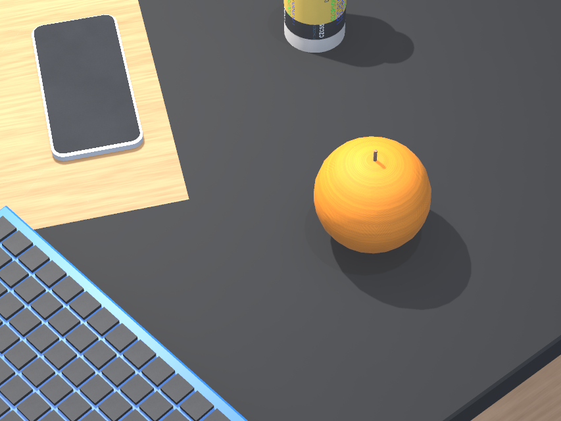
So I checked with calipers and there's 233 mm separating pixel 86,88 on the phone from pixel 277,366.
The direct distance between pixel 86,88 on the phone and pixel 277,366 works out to 233 mm.
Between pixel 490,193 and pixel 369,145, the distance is 97 mm.
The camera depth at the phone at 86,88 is 828 mm.
